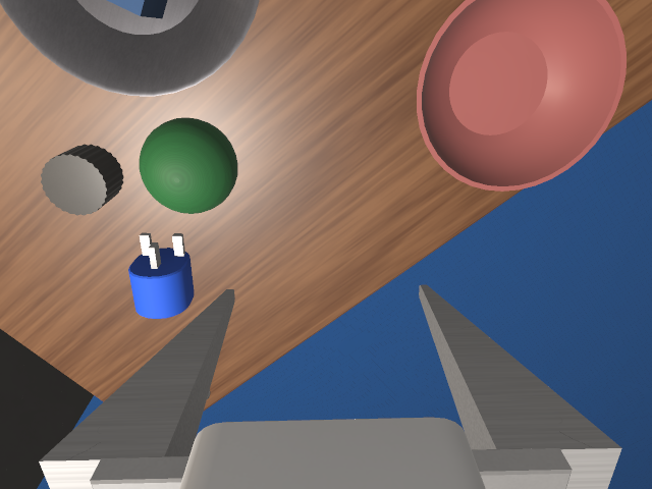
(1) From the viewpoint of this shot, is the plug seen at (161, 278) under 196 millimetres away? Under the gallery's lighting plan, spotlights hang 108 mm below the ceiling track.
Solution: No
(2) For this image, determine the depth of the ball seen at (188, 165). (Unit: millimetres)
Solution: Approximately 242 millimetres
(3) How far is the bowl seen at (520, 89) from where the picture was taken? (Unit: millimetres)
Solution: Approximately 278 millimetres
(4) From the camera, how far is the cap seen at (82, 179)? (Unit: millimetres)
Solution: Approximately 272 millimetres
